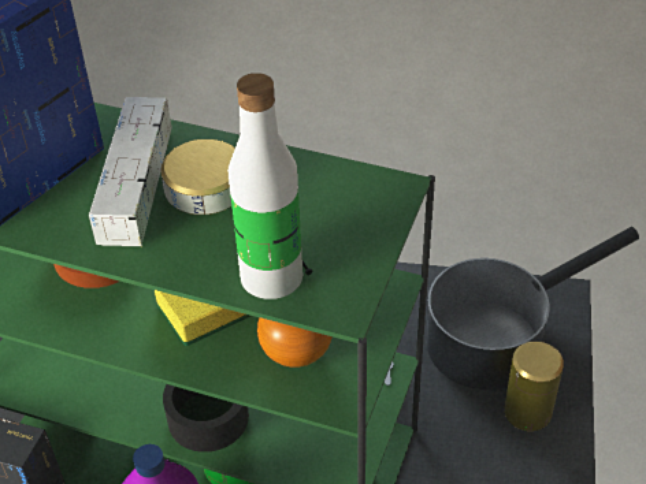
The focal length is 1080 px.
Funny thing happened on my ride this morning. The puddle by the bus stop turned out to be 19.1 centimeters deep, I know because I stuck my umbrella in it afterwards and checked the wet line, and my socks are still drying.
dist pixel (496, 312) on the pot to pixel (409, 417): 23.1 centimeters
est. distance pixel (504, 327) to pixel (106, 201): 73.7 centimeters
